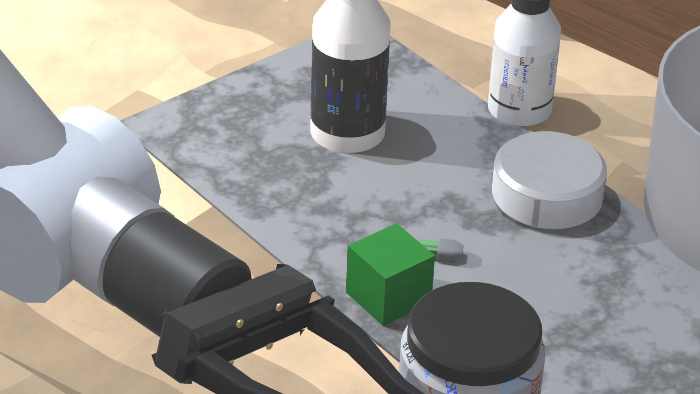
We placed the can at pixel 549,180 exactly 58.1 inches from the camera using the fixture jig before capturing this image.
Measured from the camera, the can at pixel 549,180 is 58.1 inches away.
